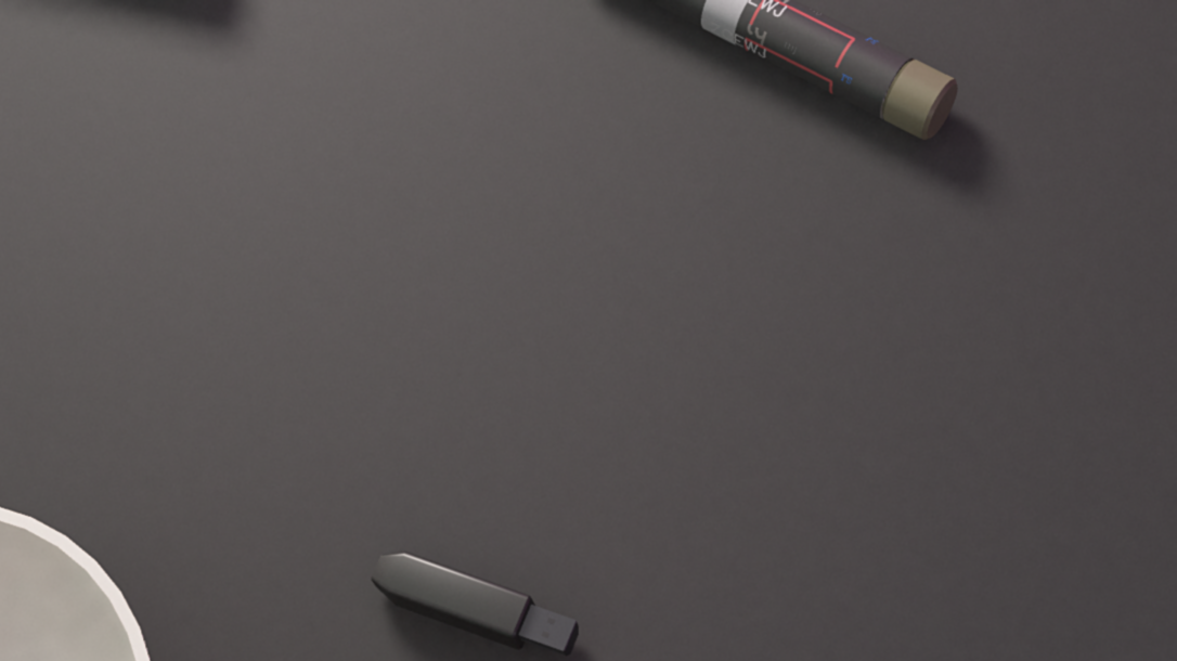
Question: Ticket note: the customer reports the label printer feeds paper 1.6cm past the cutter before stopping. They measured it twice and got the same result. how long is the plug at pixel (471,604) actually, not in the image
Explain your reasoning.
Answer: Depth: about 54.9 cm
Endpoints: (375, 569), (575, 641)
Size in pixels = sqrt((575 - 375)^2 + (641 - 569)^2) = 213 px
Focal length: about 2310 px
Real size = depth * size in pixels / focal length = 54.9 * 213 / 2310 = 5.1 cm
